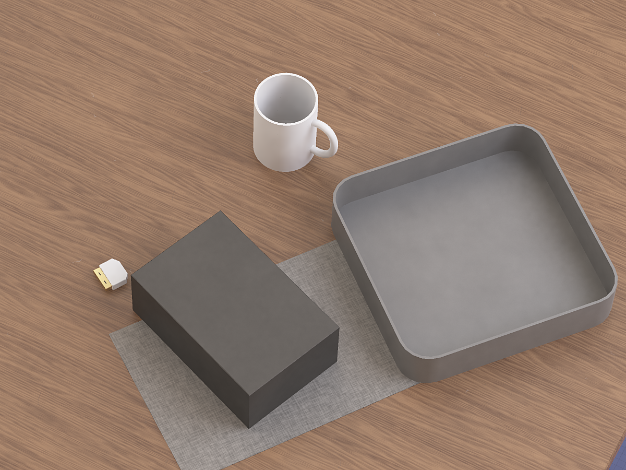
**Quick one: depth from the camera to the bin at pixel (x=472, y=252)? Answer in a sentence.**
In camera coordinates, the bin at pixel (x=472, y=252) has a depth of 11 feet.

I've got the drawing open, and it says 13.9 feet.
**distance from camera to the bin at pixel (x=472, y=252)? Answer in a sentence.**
The camera is separated from the bin at pixel (x=472, y=252) by 13.9 feet.

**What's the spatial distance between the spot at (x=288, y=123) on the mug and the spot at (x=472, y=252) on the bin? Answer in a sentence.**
The distance from the spot at (x=288, y=123) on the mug to the spot at (x=472, y=252) on the bin is 1.2 feet.

